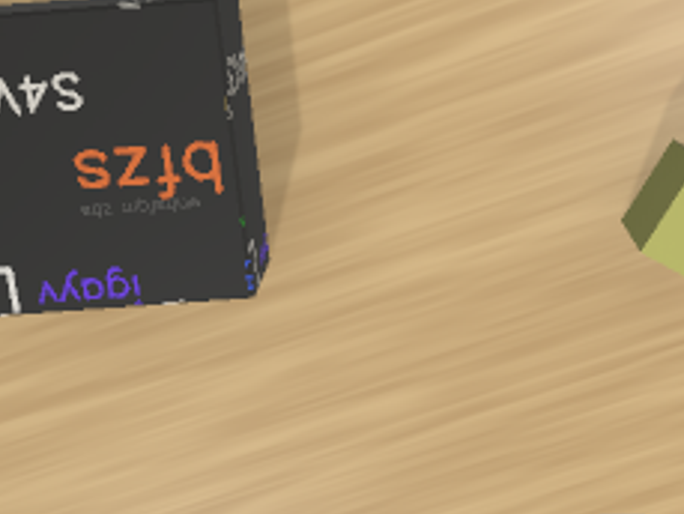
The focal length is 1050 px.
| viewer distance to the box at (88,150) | 8.6 inches. |
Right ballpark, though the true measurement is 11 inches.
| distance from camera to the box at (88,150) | 11 inches. |
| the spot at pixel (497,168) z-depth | 12 inches. |
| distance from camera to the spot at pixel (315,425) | 13.3 inches. |
